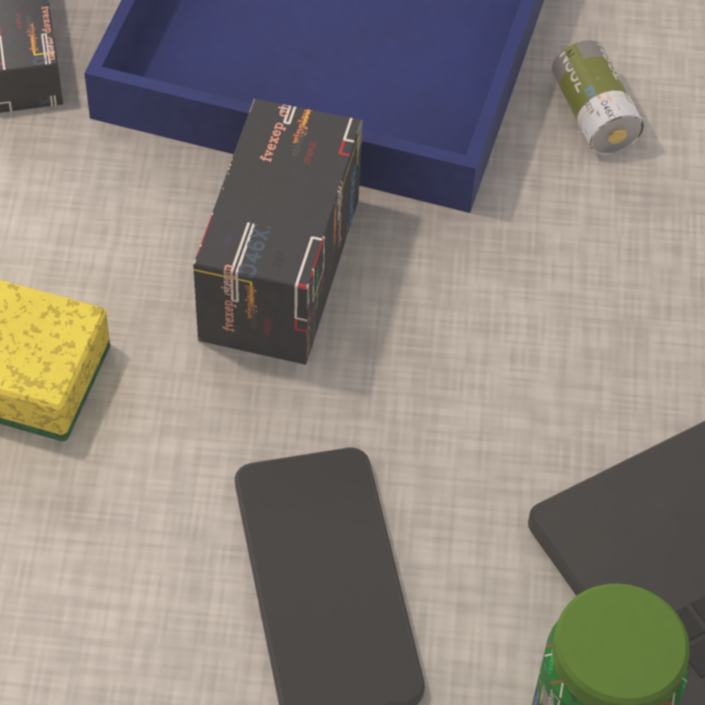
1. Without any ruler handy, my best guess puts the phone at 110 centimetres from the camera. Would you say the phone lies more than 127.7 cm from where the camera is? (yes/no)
no
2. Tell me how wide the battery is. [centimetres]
3.2 cm
